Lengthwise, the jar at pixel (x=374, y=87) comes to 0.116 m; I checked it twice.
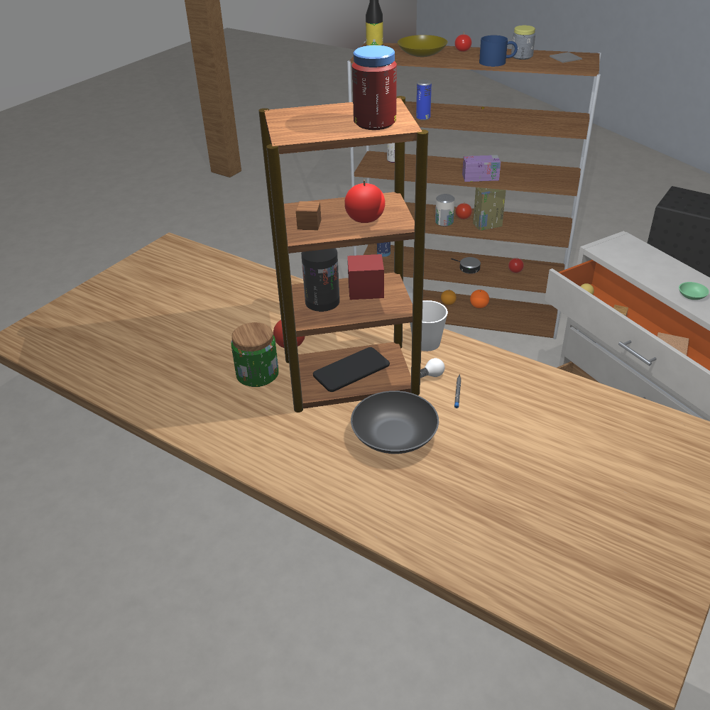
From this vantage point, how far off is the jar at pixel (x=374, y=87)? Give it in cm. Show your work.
Real size = 11.6 cm (given)
Opposite edges: (374, 45), (374, 129)
Size in pixels = 129 - 45 = 84 px
Focal length ≈ 760 px
Depth = focal length × real size / size in pixels = 760 × 11.6 / 84 = 105.0 cm
